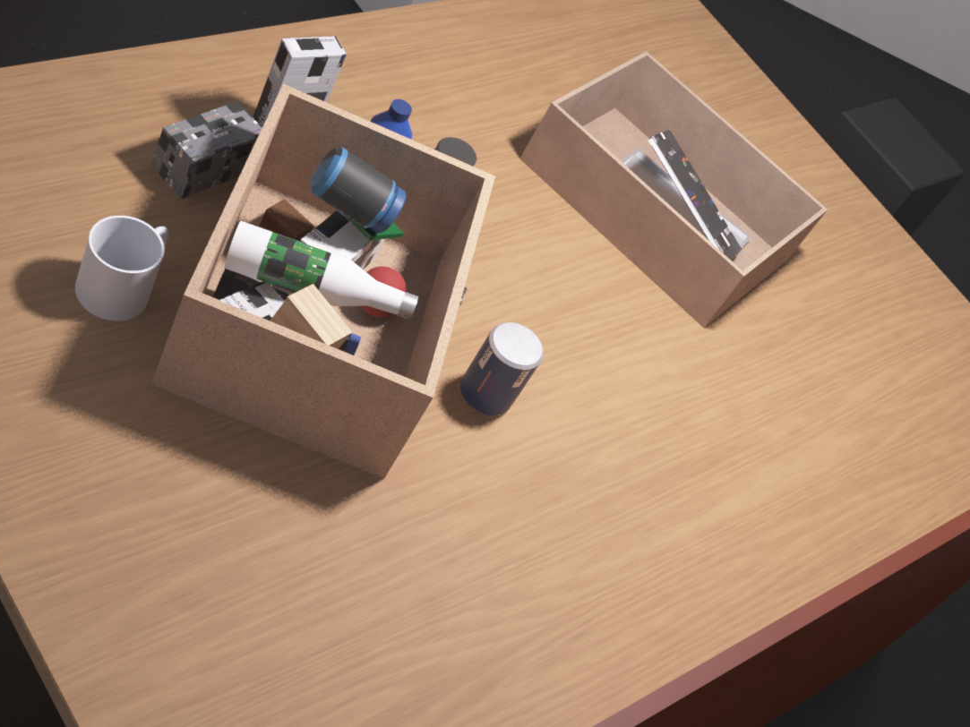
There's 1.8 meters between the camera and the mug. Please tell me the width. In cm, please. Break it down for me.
Depth ≈ 180.0 cm (from the question)
Edge pixels: (82, 257), (155, 278)
Size in pixels = √((155 − 82)² + (278 − 257)²) = 76 px
Focal length ≈ 1490 px
Actual size = depth × size in pixels / focal length = 180.0 × 76 / 1490 = 9.2 cm
